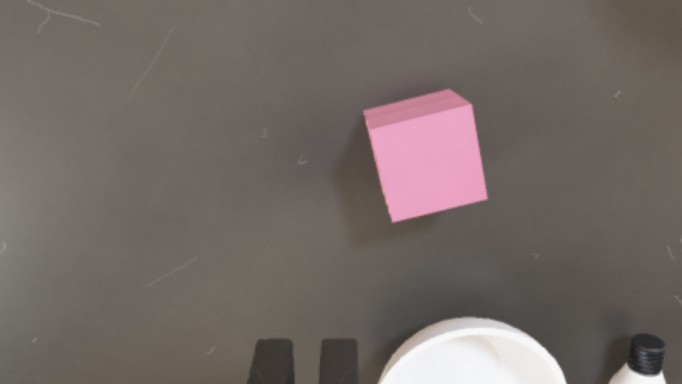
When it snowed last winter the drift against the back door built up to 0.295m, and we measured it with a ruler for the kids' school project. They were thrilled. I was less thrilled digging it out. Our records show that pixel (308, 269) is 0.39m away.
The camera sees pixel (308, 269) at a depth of 0.39m.
